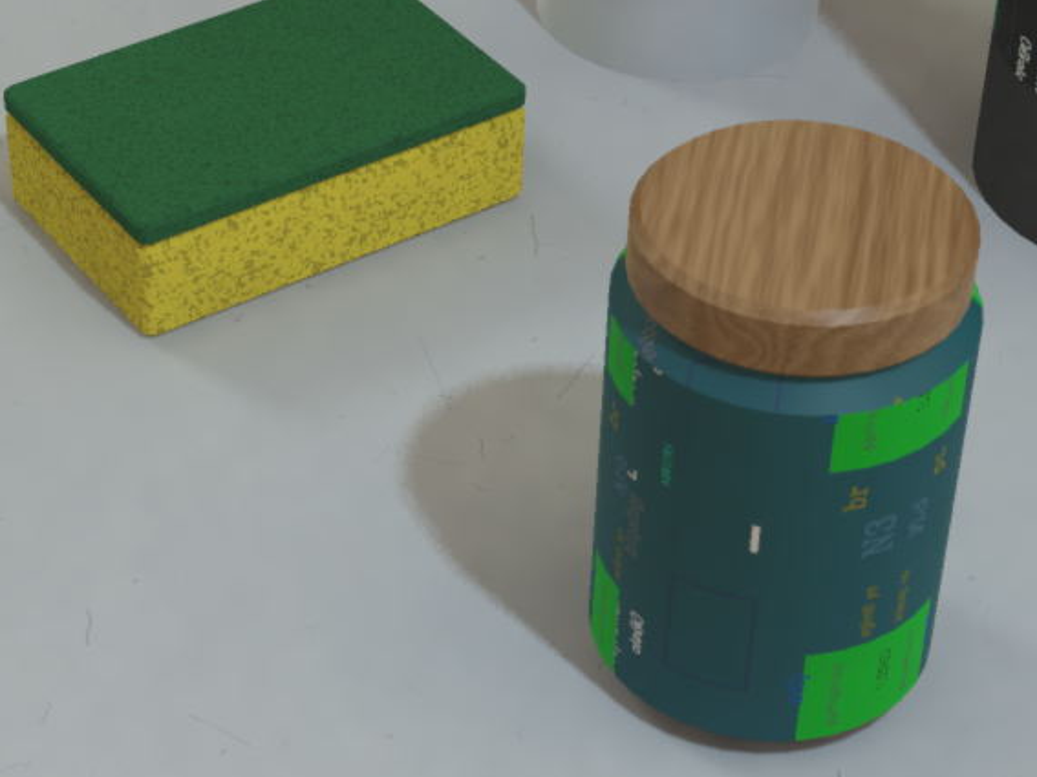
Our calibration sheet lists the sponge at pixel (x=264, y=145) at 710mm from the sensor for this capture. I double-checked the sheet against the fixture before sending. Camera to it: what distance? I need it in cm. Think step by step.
Distance: about 71.0 cm (given)
No estimate is needed, so the answer is 71.0 cm.
